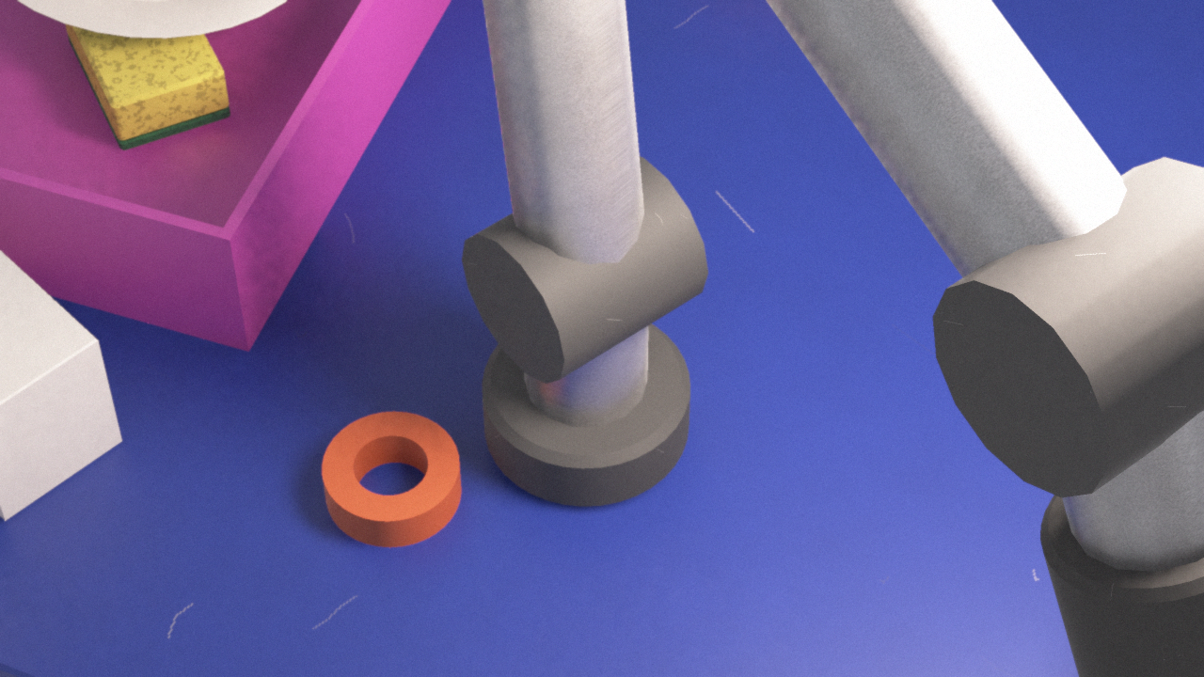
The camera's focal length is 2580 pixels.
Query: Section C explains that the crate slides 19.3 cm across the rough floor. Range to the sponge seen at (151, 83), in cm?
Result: 122.8 cm
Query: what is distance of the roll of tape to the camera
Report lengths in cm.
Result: 108.5 cm
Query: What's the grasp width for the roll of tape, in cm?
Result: 5.7 cm
